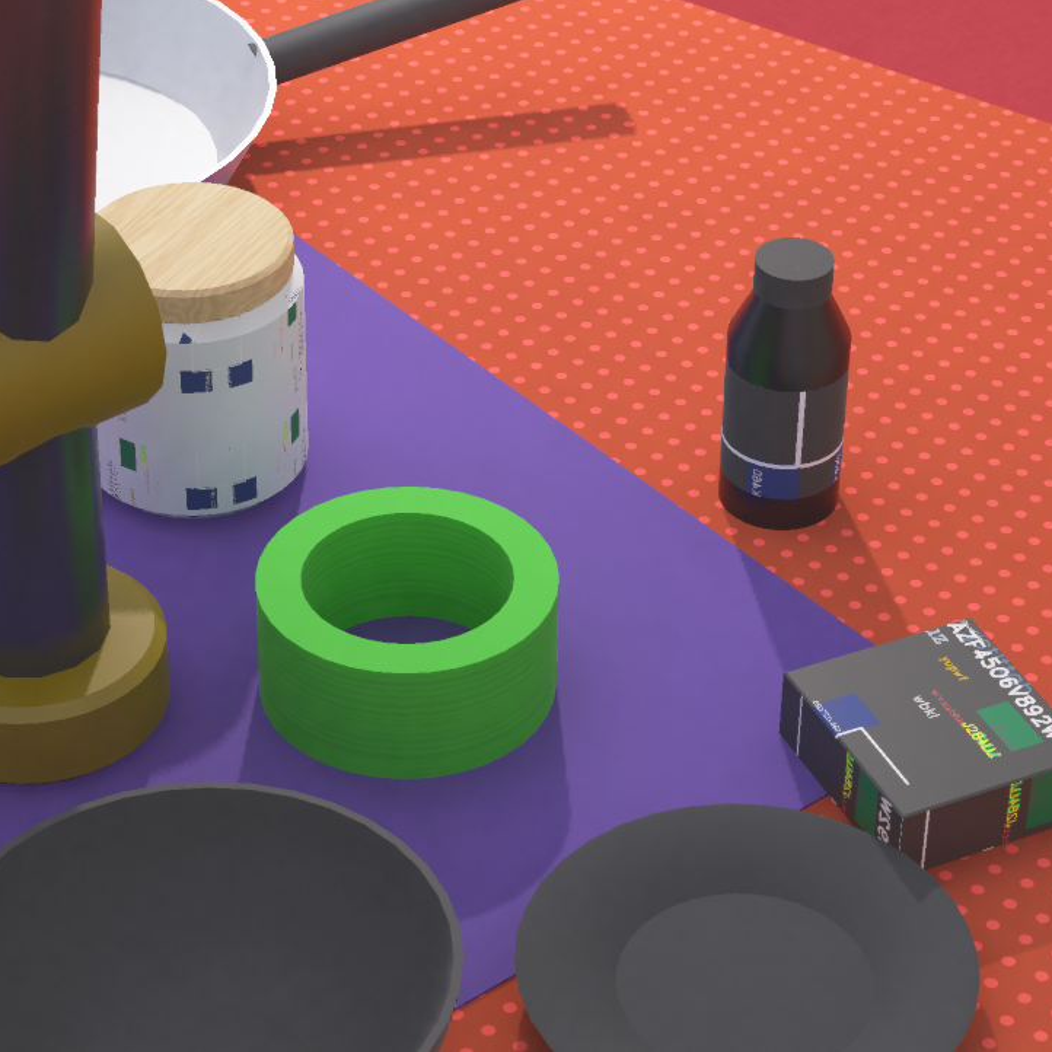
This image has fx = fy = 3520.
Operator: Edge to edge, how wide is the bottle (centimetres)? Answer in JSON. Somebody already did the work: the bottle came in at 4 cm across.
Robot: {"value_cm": 4}
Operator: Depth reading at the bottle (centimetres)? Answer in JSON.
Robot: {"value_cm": 112.9}
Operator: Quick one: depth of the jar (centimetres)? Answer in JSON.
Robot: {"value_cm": 111.4}
